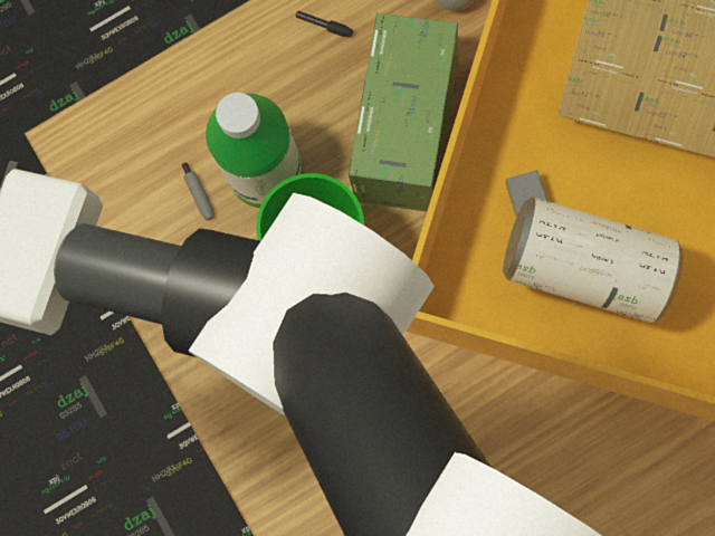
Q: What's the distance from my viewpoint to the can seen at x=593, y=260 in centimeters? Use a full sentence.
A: The can seen at x=593, y=260 sits 97.2 cm from the camera.
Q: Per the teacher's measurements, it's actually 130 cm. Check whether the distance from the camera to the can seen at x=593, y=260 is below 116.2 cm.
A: no
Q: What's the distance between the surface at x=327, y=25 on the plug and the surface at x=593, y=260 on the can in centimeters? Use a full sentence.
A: The surface at x=327, y=25 on the plug and the surface at x=593, y=260 on the can are 41.3 cm apart.
